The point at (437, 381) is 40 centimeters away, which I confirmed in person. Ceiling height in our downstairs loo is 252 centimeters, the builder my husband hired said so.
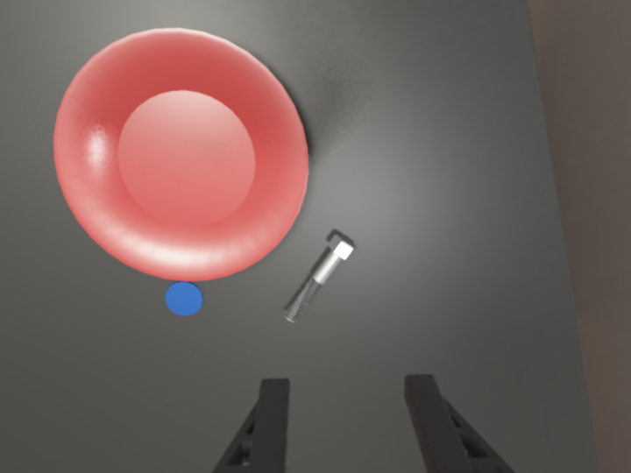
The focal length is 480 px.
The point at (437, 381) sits 40 centimeters from the camera.
